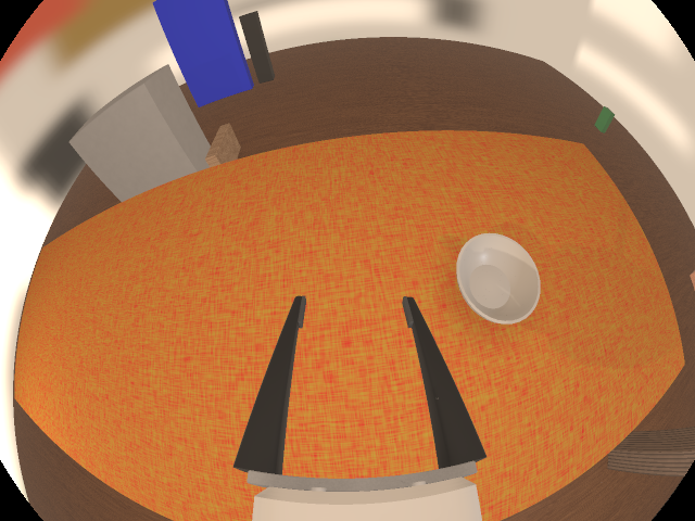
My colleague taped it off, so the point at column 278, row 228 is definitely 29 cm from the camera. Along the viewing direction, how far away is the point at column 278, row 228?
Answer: 29 cm
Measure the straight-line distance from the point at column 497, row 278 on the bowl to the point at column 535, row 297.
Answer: ~4.9 cm
